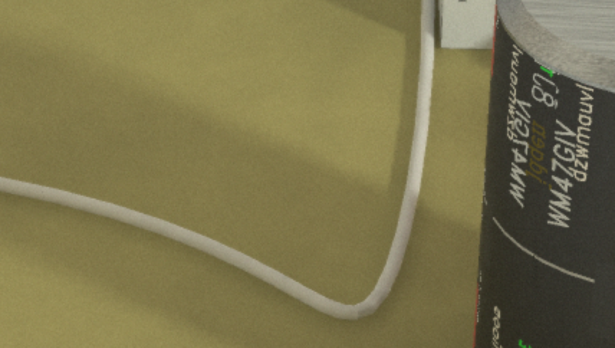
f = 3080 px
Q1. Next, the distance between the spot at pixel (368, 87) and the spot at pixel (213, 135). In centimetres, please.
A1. approx. 4.8 cm

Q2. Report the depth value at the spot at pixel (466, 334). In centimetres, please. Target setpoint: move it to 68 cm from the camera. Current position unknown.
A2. approx. 73.3 cm

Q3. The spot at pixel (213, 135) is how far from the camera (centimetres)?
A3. approx. 80.4 cm

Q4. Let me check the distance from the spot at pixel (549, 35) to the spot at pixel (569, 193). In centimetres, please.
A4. approx. 3.4 cm

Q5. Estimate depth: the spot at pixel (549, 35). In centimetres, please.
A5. approx. 63.5 cm

